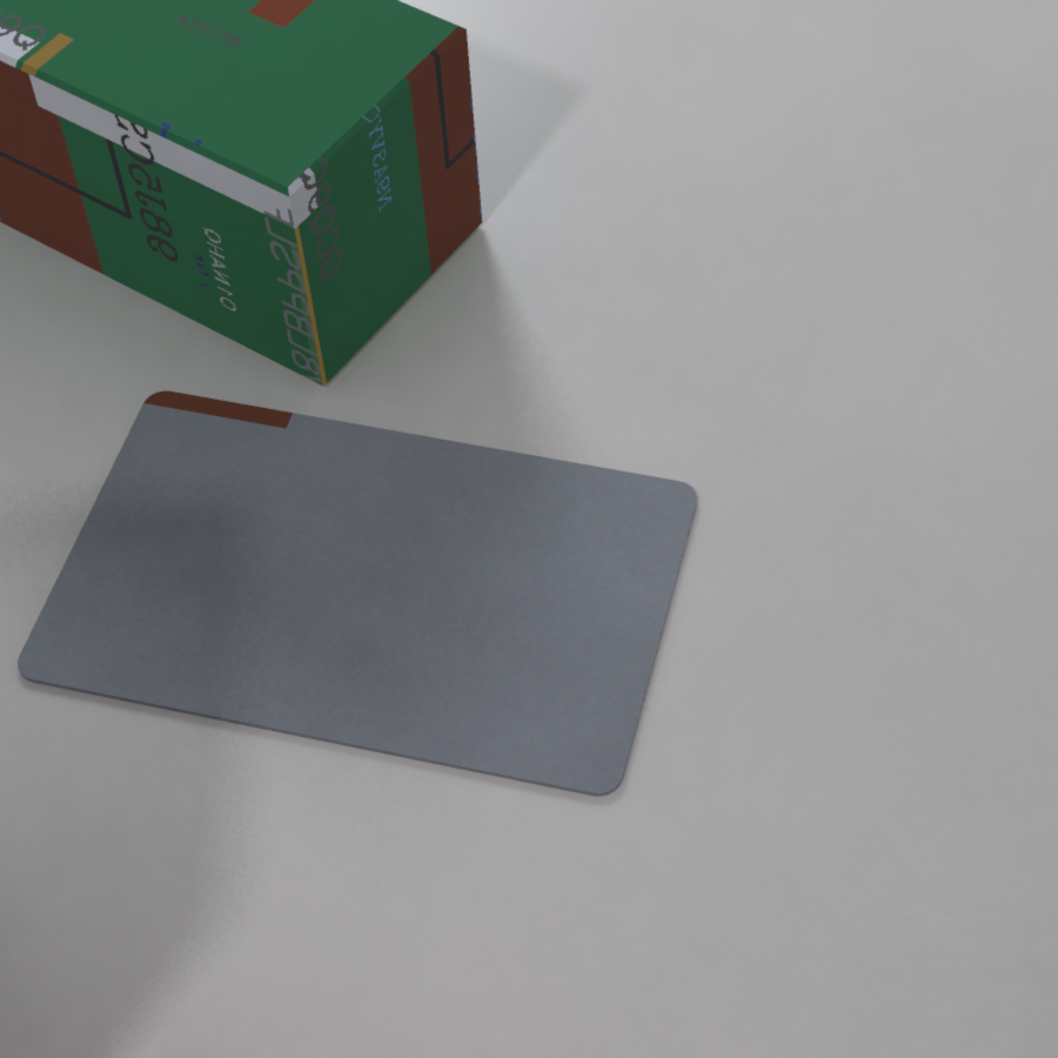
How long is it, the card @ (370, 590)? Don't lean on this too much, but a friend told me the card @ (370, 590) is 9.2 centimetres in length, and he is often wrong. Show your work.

Depth ≈ 29.6 cm
Edge pixels: (83, 526), (658, 643)
Span in the image = √((658 - 83)² + (643 - 526)²) = 587 px
Focal length ≈ 2080 px
Physical span = depth · span in the image / focal length = 29.6 · 587 / 2080 = 8.4 cm
